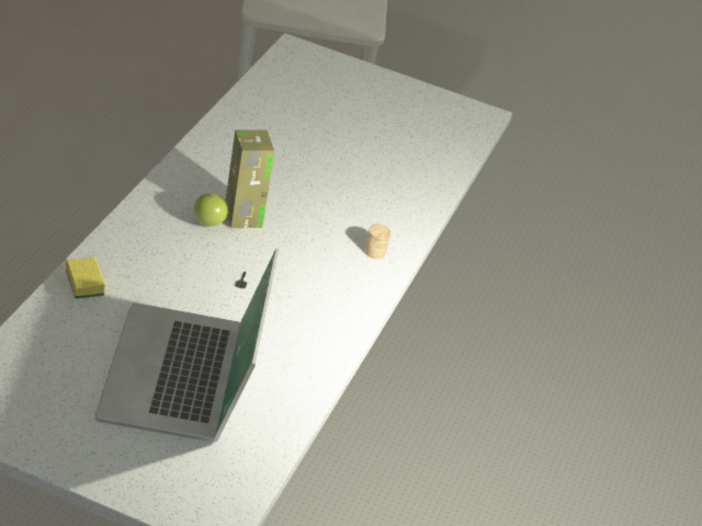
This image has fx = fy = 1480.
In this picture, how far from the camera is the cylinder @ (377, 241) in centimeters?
Its depth is about 316 centimeters.
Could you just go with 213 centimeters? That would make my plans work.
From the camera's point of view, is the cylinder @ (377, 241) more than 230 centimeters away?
yes
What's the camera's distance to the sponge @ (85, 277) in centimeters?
It's about 294 centimeters away.
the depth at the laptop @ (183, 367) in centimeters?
Looks like 281 centimeters.
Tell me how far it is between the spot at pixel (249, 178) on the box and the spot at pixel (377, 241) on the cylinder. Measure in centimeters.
I'd say 31 centimeters.
